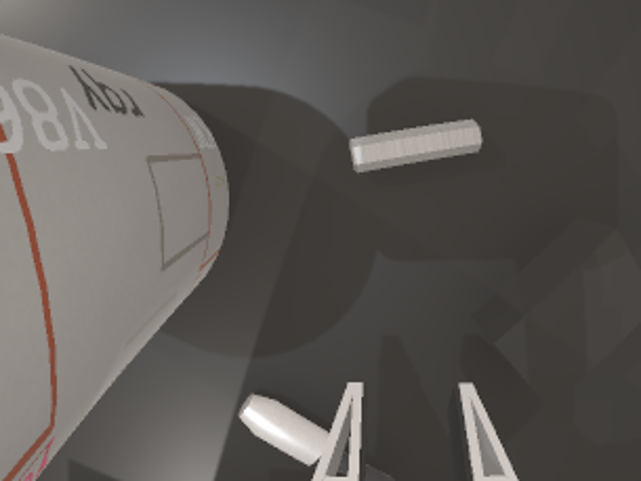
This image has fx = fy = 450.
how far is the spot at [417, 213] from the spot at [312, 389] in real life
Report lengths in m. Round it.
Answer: 0.06 m
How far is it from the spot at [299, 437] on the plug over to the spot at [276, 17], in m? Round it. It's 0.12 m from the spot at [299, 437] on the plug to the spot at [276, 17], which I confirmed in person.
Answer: 0.12 m
